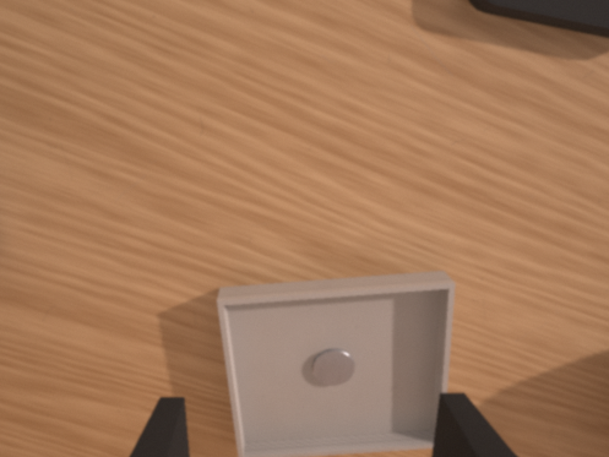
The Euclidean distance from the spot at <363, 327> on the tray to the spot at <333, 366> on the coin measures 2.2 cm.
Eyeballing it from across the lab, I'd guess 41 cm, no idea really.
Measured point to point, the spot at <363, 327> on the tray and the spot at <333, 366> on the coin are 2.2 cm apart.
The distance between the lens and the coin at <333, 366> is 18.3 cm.
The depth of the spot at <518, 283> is 18.3 cm.
